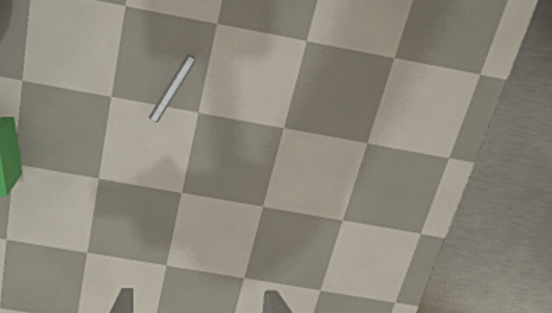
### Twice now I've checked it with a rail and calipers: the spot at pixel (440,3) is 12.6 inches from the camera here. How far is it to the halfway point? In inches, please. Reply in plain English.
That comes to 6.3 inches.

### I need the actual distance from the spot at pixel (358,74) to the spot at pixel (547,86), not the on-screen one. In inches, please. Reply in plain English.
I get 41.2 inches.

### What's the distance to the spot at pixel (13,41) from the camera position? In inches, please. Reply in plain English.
11.1 inches from the camera.

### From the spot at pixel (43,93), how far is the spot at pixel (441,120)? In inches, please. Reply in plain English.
8.7 inches

